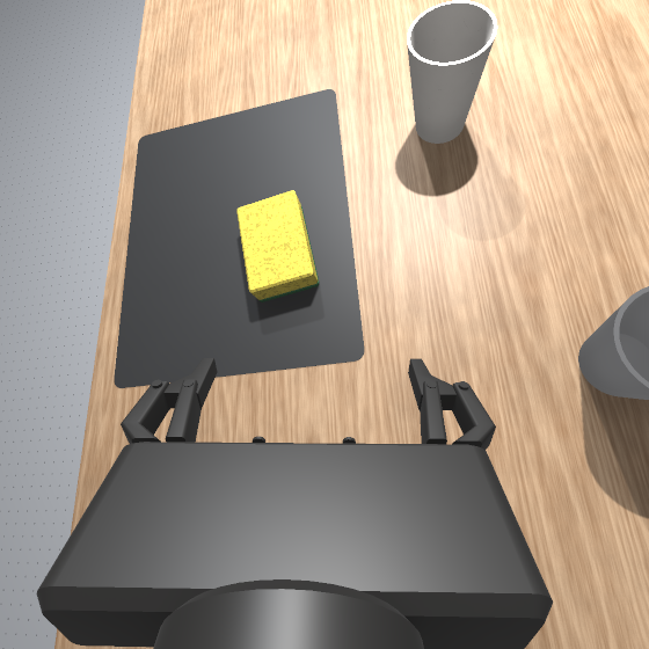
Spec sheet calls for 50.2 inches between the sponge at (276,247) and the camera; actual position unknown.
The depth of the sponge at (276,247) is 13.6 inches.
